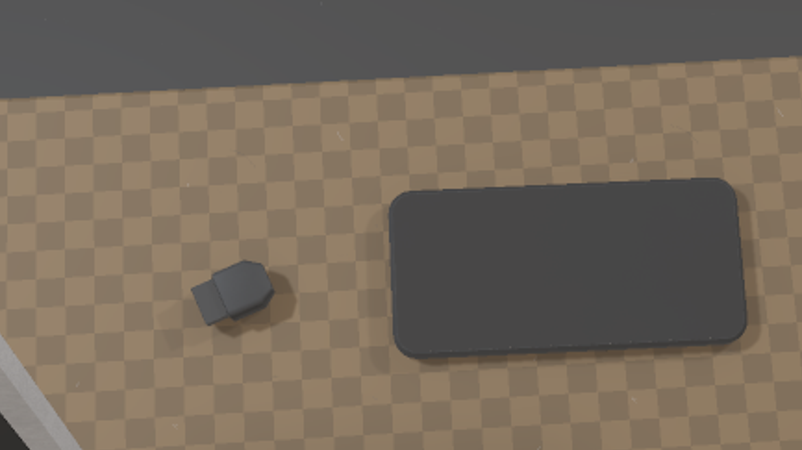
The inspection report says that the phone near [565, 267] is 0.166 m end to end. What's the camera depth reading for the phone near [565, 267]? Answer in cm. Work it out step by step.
Physical size = 16.6 cm (your figure)
Opposite edges: (392, 275), (742, 260)
Apparent size = √((742 - 392)² + (275 - 260)²) = 350 px
Focal length ≈ 1280 px
Distance from the camera = focal length × physical size / apparent size = 1280 × 16.6 / 350 = 60.7 cm
